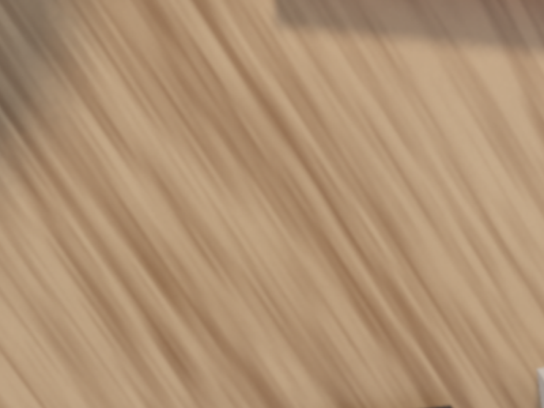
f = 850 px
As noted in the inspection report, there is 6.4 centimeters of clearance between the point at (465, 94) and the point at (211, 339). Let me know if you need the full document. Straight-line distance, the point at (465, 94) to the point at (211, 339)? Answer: Straight line: 6.4 centimeters.
